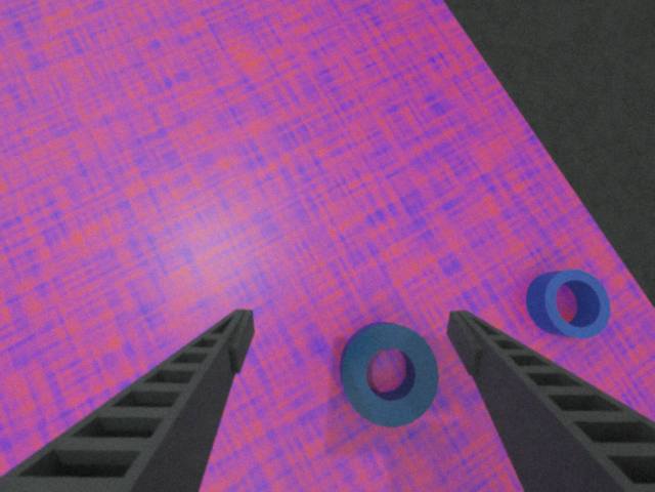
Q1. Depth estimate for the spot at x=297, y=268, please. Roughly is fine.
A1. 0.23 m.

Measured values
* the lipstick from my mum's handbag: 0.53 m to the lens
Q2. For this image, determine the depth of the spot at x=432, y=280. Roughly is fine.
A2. 0.23 m.

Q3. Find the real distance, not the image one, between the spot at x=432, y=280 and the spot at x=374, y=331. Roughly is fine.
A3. 0.06 m.

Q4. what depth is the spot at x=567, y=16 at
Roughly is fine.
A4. 1.32 m.

